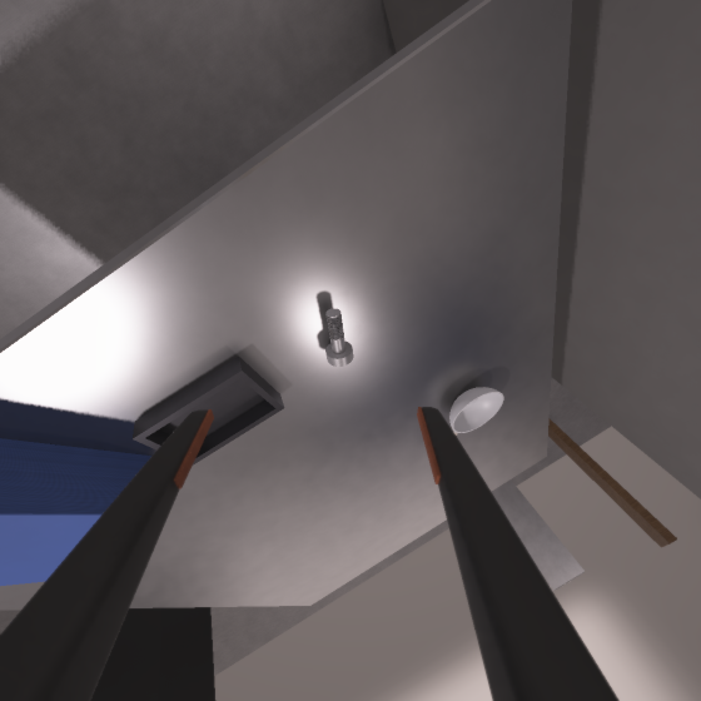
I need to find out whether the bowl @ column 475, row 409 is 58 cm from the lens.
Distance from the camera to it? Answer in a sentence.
I'd say 58.4 cm.
